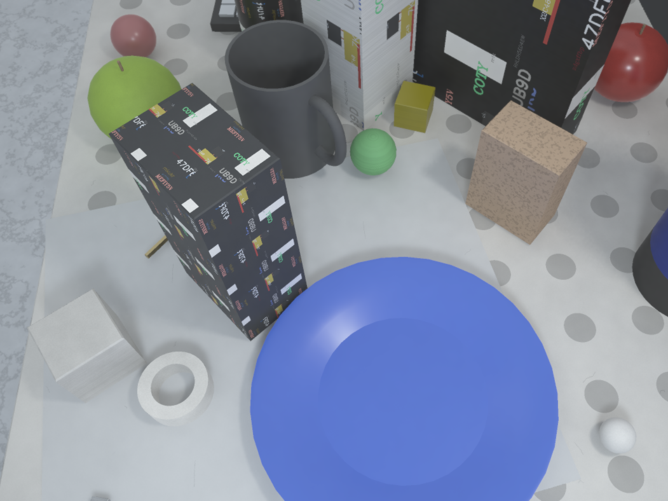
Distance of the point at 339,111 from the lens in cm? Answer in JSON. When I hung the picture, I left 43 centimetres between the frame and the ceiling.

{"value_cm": 60.4}

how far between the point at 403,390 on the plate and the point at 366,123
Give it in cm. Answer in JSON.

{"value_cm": 26.8}

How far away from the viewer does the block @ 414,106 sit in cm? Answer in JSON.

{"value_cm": 56.6}

